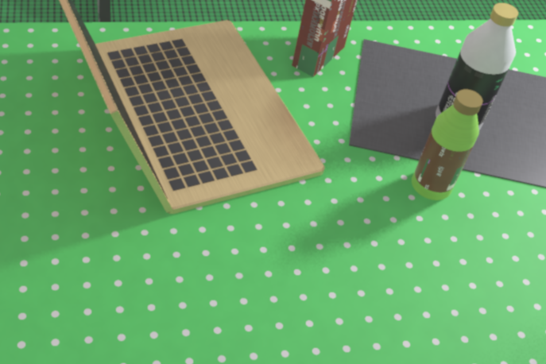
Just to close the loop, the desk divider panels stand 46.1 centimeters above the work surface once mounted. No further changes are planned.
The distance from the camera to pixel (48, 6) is 246.8 centimeters.
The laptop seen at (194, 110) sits 105.6 centimeters from the camera.
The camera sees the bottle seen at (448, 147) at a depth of 95.9 centimeters.
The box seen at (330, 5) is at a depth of 105.8 centimeters.
